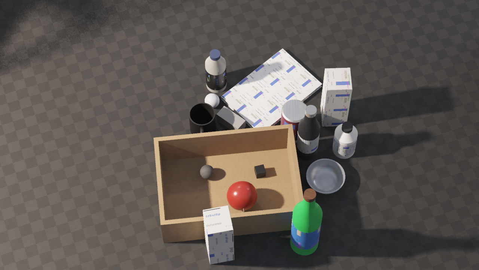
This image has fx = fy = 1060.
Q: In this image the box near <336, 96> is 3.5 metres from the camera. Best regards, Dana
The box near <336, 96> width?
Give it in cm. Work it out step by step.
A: Distance ≈ 350.0 cm (given)
Endpoints: (322, 95), (350, 99)
Apparent span = √((350 − 322)² + (99 − 95)²) = 28 px
Physical span = distance × apparent span ÷ focal length = 350.0 × 28 ÷ 1060 = 9.2 cm
